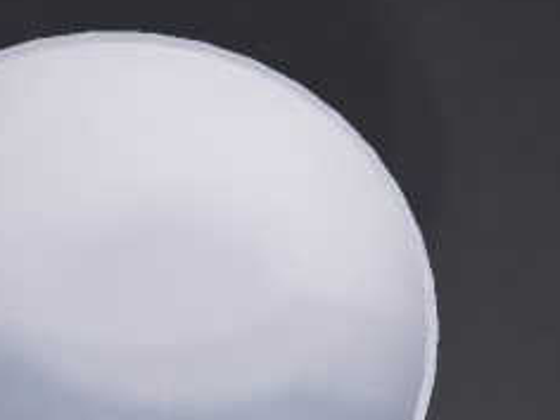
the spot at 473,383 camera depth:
18.5 centimetres.
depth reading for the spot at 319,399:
17.6 centimetres.
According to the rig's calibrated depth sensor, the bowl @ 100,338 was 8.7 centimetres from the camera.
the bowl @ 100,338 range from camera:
8.7 centimetres.
